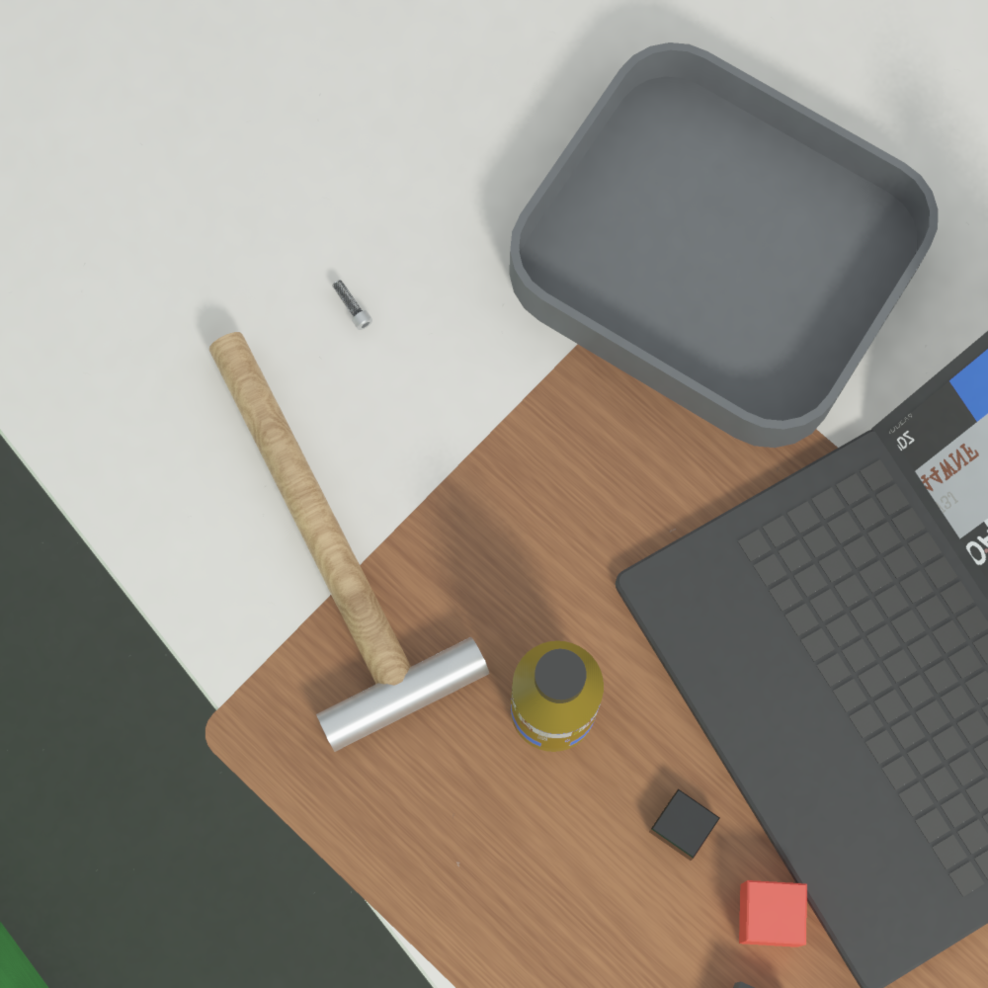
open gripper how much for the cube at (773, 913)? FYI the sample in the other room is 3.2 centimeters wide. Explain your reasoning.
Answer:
Distance from the camera ≈ 116.7 cm
Opposite edges: (740, 912), (805, 914)
Size in the image = sqrt((805 - 740)^2 + (914 - 912)^2) = 65 px
Focal length ≈ 1920 px
True size = distance from the camera * size in the image / focal length = 116.7 * 65 / 1920 = 4.0 cm
